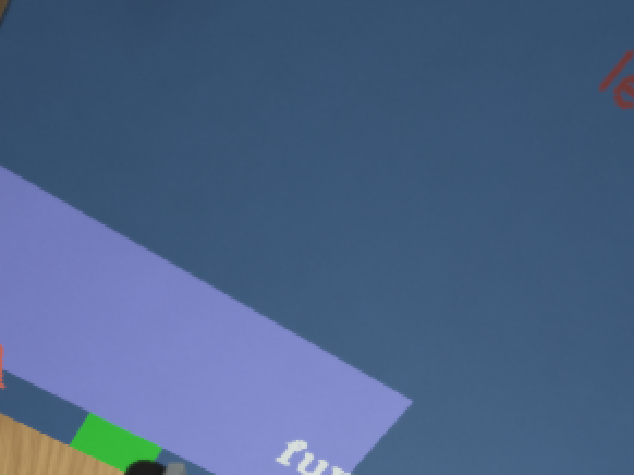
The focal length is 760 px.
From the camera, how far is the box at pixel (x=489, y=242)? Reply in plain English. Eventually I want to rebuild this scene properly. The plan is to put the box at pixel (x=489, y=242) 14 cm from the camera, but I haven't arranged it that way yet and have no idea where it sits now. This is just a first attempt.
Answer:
Depth: 13 cm.
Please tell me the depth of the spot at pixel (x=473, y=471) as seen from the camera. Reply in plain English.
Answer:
Close to 15 cm.
